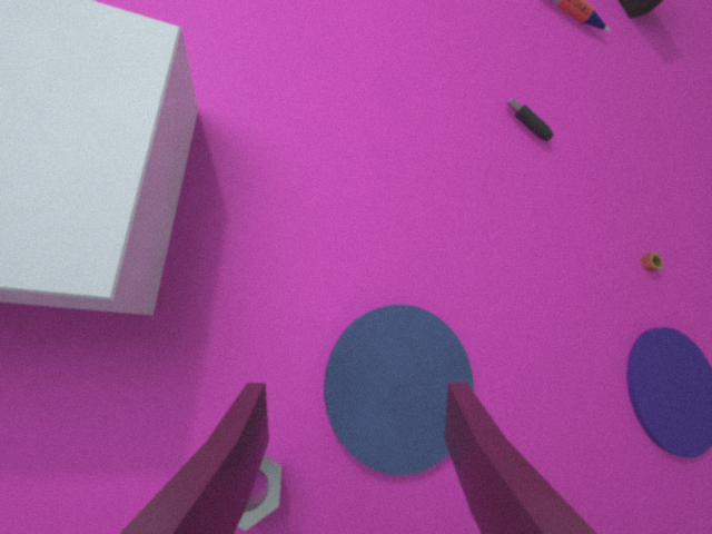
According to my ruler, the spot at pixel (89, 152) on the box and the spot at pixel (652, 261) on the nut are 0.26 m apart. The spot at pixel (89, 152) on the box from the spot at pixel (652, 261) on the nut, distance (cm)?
26 cm
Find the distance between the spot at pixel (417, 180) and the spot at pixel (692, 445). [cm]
19.4 cm
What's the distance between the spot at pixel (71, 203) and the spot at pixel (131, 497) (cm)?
8.9 cm
